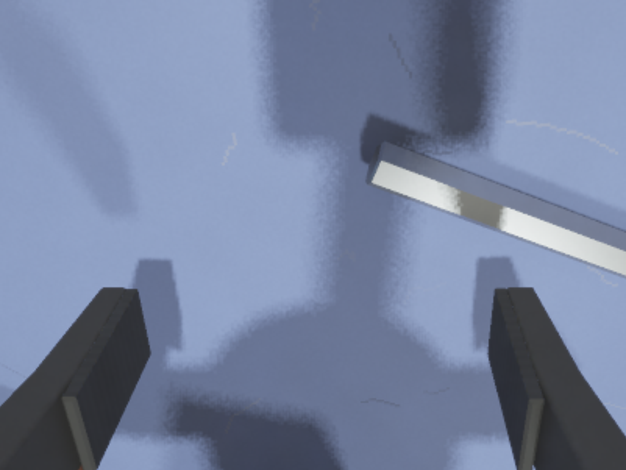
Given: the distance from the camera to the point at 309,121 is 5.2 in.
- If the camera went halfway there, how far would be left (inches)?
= 2.6
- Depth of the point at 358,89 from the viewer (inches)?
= 5.1
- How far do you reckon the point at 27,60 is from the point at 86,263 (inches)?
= 1.7
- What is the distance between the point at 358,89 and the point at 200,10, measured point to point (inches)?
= 1.2
